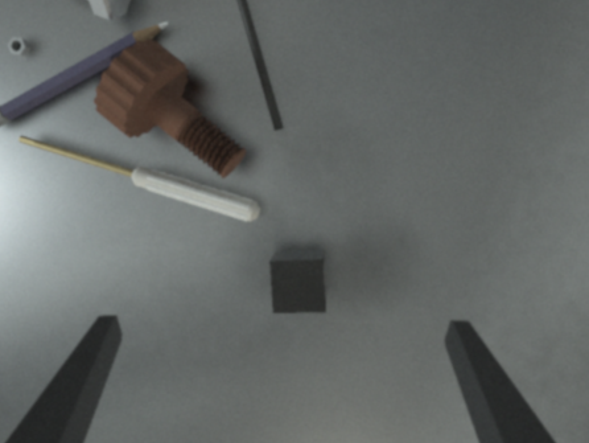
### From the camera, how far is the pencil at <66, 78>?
About 23.7 centimeters

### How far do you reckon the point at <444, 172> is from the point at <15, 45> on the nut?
About 25.7 centimeters

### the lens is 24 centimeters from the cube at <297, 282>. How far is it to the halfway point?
12 centimeters

